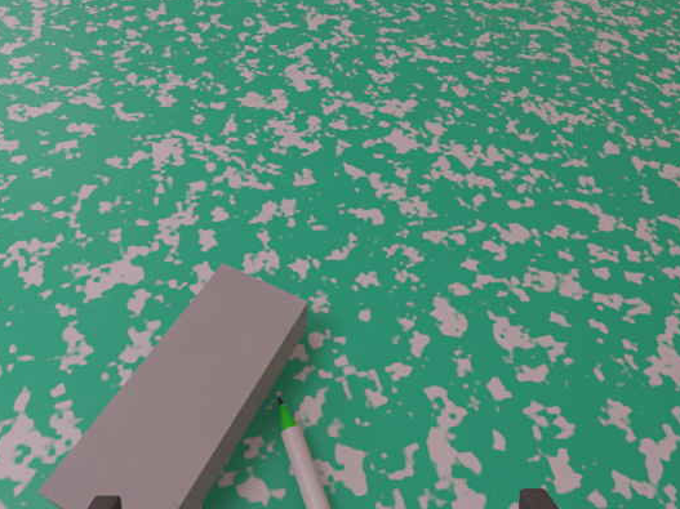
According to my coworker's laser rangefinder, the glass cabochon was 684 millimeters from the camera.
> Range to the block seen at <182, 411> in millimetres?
176 millimeters.
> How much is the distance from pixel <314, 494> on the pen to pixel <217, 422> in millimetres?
42 millimeters.
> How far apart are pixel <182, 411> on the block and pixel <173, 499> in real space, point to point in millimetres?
28 millimeters.
